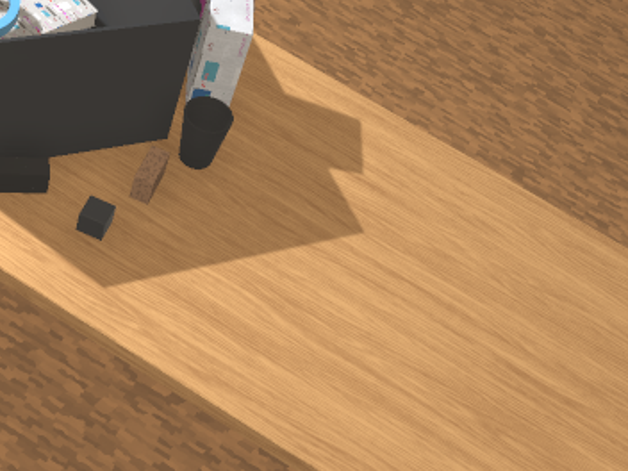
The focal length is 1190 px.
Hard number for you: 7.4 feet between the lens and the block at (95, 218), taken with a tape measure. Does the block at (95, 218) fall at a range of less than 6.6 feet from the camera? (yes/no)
no
